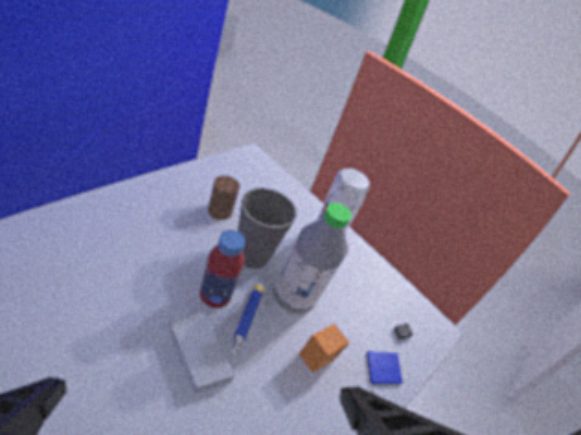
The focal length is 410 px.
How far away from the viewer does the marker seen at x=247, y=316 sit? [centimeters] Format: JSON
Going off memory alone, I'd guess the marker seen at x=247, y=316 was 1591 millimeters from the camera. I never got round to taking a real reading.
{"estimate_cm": 51.3}
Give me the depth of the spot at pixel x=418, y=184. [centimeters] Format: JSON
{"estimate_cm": 95.2}
